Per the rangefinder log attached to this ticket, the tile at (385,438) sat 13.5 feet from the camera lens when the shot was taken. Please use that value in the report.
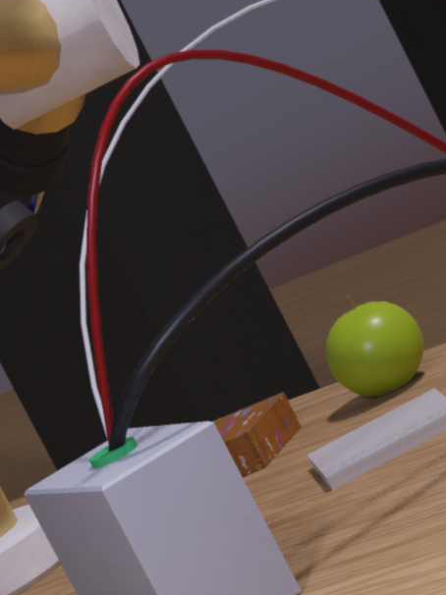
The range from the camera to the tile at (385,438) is 13.5 feet.
